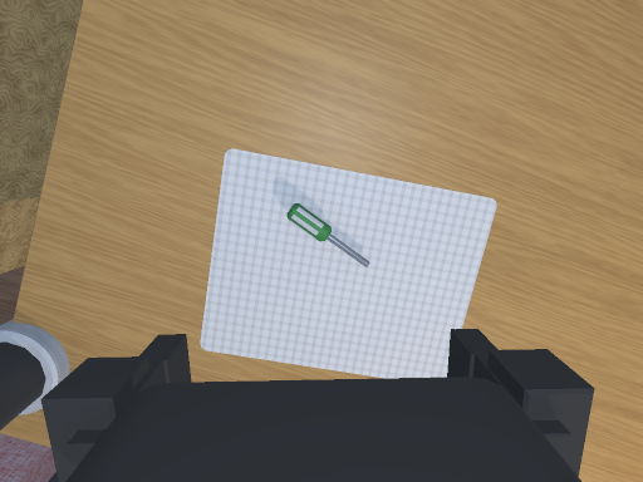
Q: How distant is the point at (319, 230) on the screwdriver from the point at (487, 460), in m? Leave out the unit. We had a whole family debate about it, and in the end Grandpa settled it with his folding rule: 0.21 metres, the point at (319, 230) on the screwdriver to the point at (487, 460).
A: 0.21
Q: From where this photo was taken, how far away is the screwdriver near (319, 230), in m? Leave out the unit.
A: 0.256
